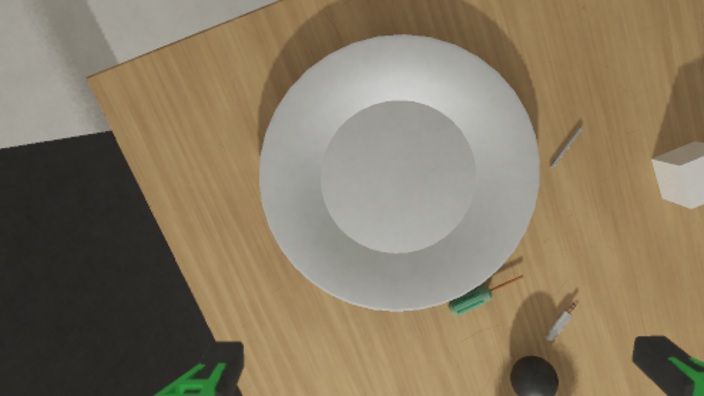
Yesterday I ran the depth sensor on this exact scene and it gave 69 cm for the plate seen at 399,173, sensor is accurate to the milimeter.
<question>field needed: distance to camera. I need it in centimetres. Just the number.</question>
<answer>69</answer>
